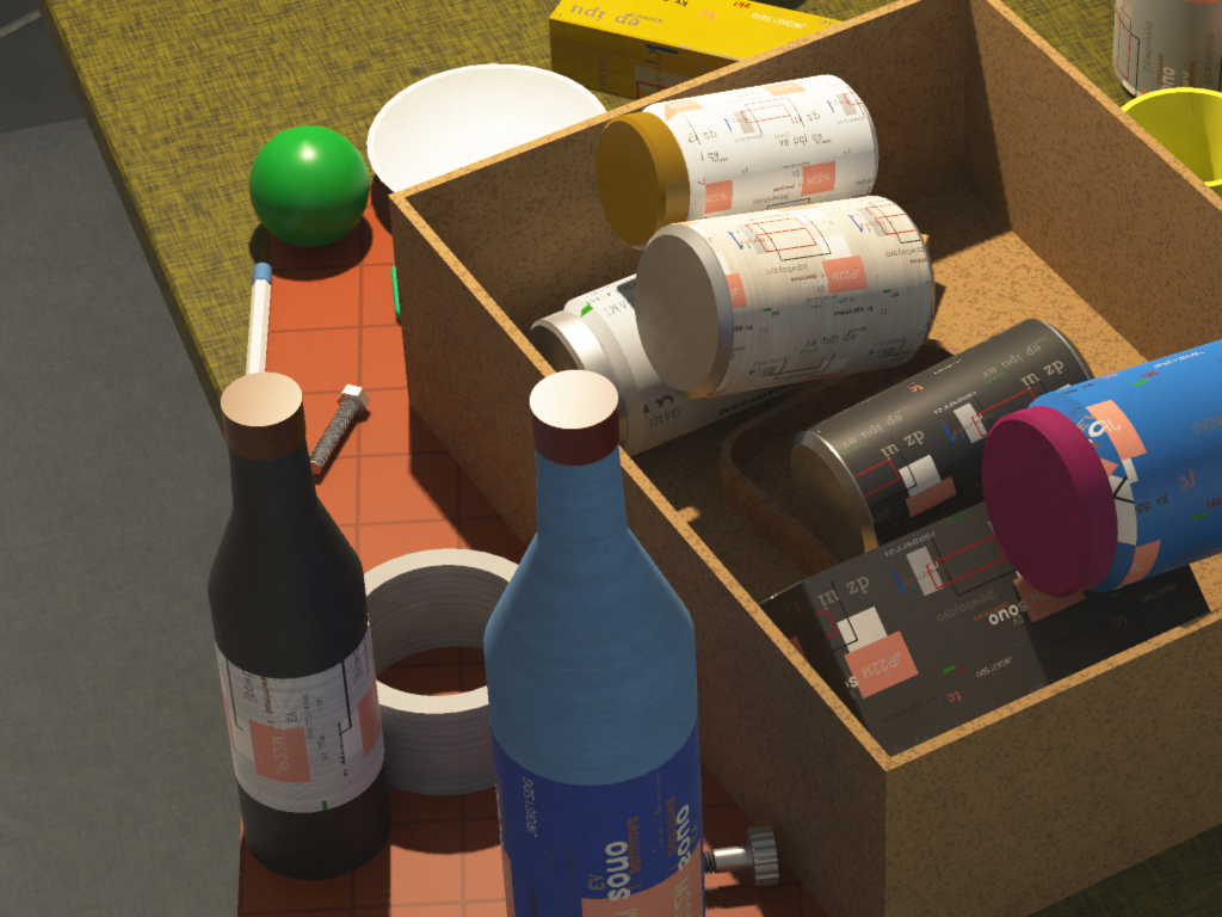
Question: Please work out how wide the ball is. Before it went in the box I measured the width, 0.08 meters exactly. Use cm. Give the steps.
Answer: Physical size ≈ 8.0 cm (as stated)
Answer: 8.0 cm
